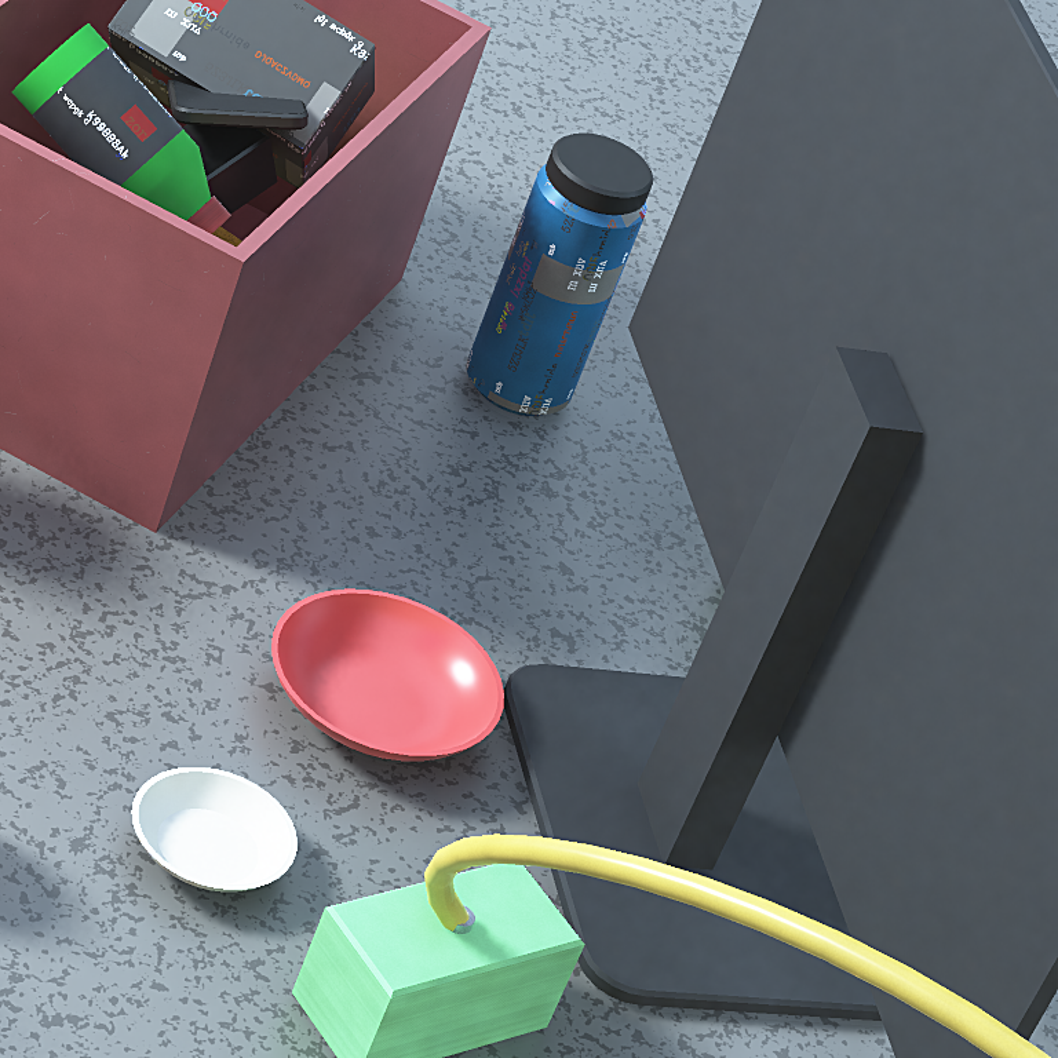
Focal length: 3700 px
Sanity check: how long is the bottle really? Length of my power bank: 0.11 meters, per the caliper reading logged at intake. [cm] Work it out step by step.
Distance from the camera ≈ 181.0 cm
Endpoints: (49, 57), (204, 229)
Apparent size = √((204 − 49)² + (229 − 57)²) = 232 px
Actual size = distance from the camera × apparent size / focal length = 181.0 × 232 / 3700 = 11.3 cm
